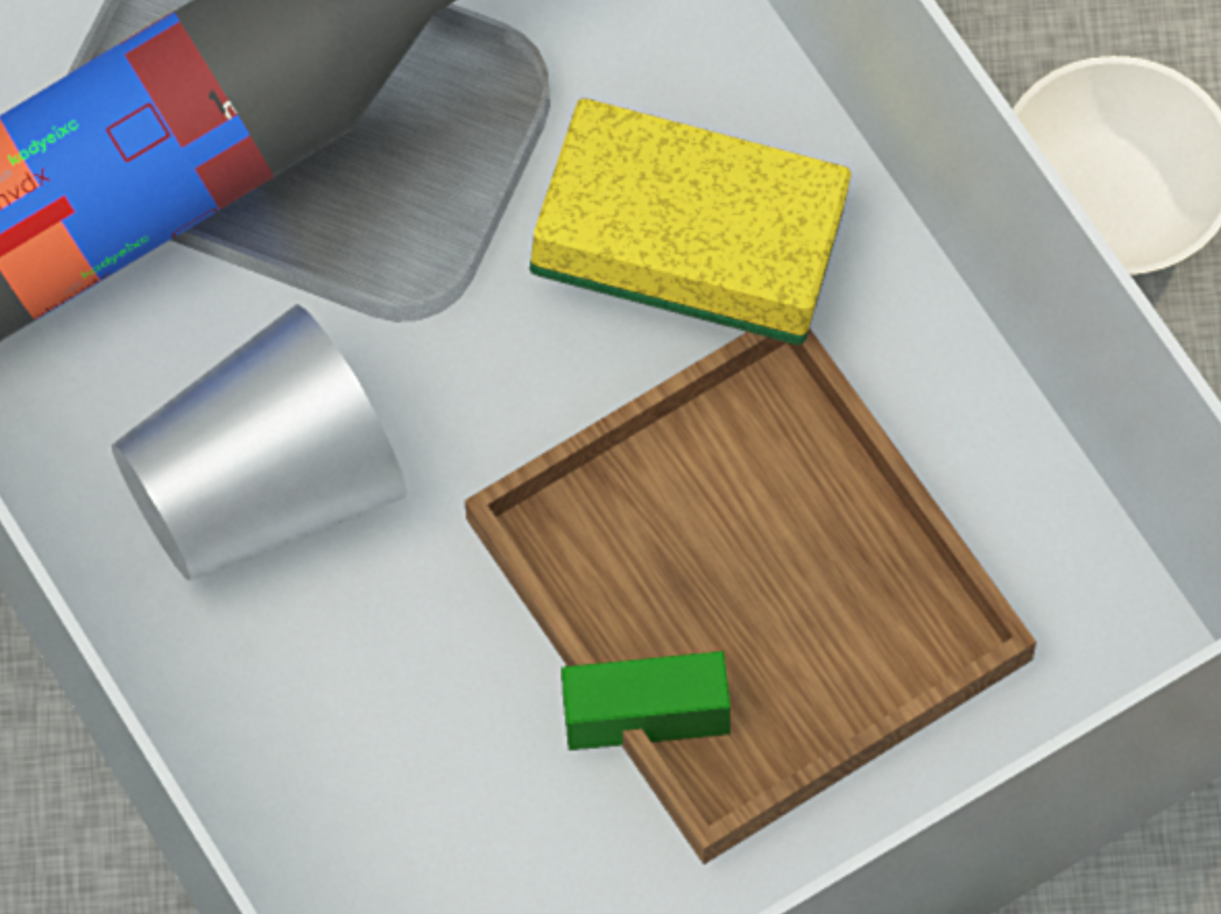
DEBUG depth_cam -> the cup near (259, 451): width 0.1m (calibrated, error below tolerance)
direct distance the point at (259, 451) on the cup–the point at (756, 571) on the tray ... 0.2m.
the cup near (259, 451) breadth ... 0.1m.
